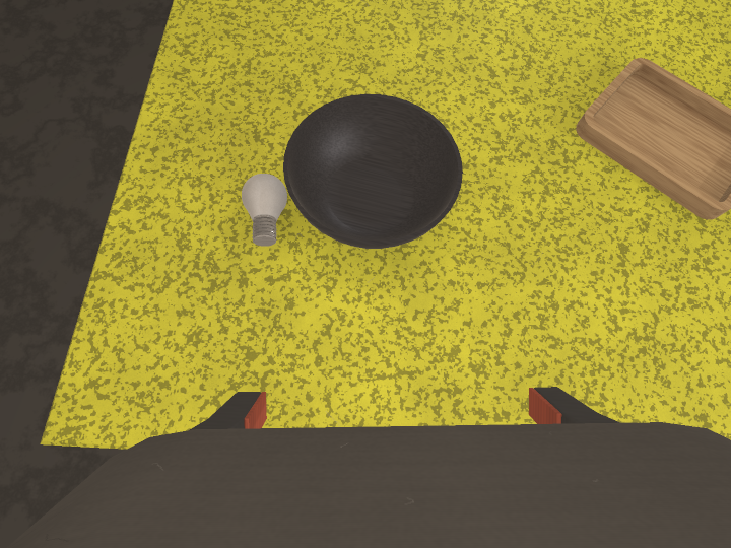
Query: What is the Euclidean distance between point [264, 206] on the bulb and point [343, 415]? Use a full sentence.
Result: The straight-line distance between point [264, 206] on the bulb and point [343, 415] is 0.153 metres.
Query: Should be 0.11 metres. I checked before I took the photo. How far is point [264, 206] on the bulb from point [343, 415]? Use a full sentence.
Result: The vector from point [264, 206] on the bulb to point [343, 415] has a length of 0.11 metres.
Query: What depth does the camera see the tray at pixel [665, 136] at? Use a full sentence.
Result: The tray at pixel [665, 136] is at a depth of 0.277 metres.
